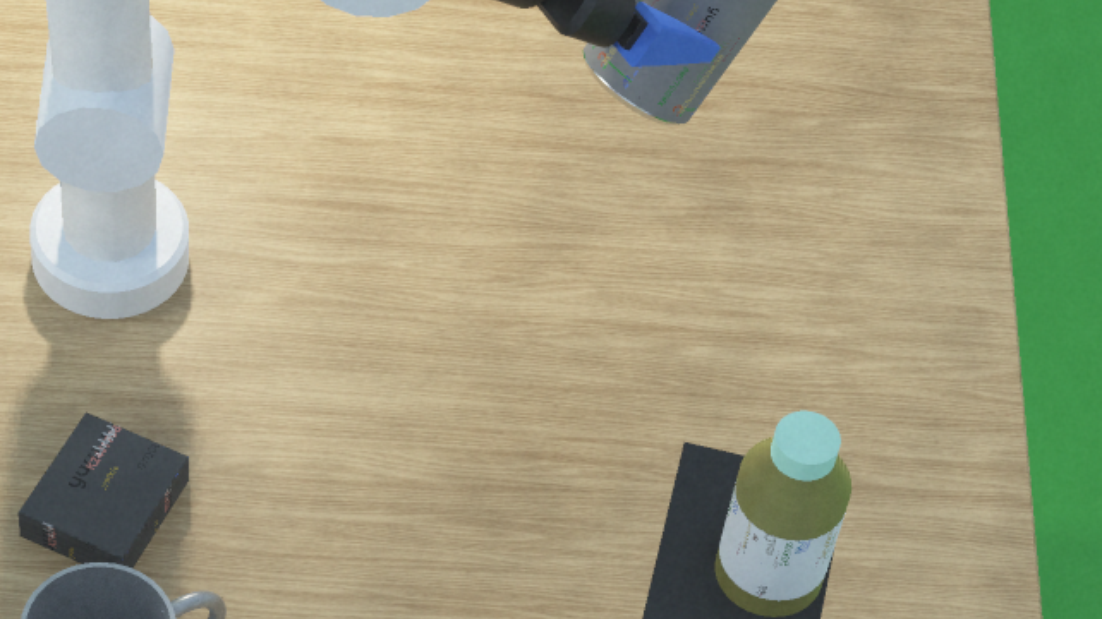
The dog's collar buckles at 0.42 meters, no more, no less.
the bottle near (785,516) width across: 0.05 meters
